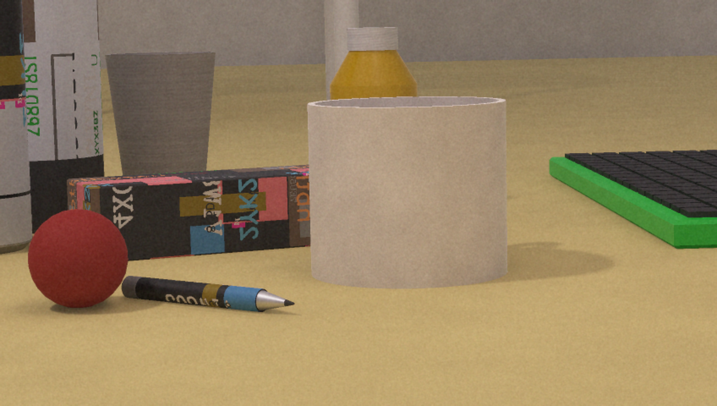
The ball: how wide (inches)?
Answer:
~1.5 inches
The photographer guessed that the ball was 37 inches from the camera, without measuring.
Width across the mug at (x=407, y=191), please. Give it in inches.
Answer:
~3.4 inches
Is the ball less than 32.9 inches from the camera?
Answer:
yes
